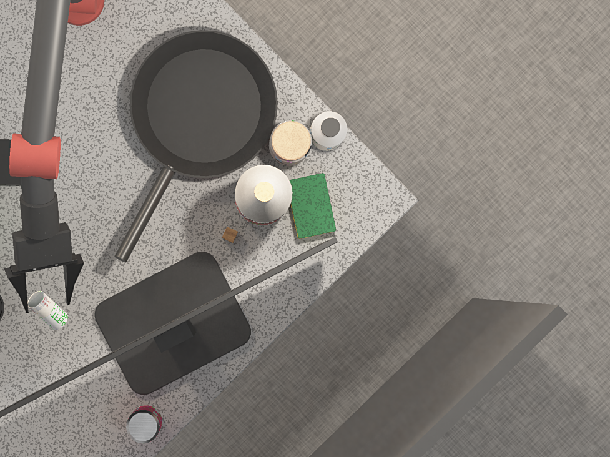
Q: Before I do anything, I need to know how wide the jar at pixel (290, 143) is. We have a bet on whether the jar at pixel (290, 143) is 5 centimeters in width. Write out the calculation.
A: Depth ≈ 361.1 cm
Opposite edges: (274, 158), (305, 127)
Span in the image = √((305 - 274)² + (158 - 127)²) = 44 px
Focal length ≈ 2280 px
Real span = depth × span in the image / focal length = 361.1 × 44 / 2280 = 7.0 cm
